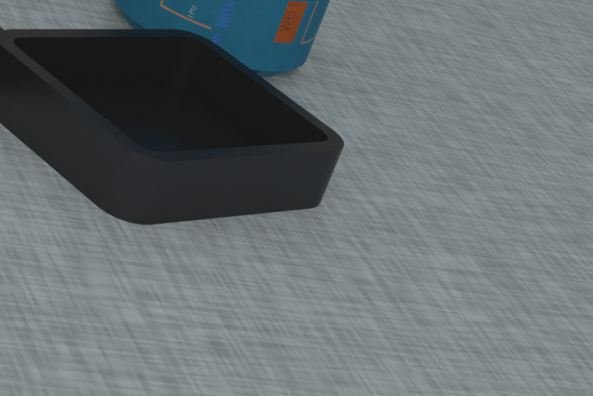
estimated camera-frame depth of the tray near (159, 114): 692mm.
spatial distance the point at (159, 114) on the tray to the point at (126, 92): 16mm.
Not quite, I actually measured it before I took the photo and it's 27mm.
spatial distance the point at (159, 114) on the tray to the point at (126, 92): 27mm.
